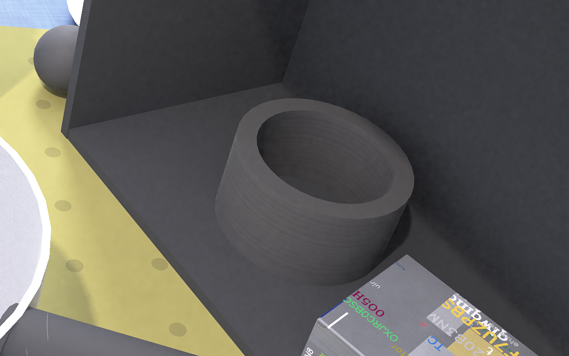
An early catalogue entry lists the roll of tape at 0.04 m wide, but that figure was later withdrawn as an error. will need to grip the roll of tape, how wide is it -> 0.093 m.
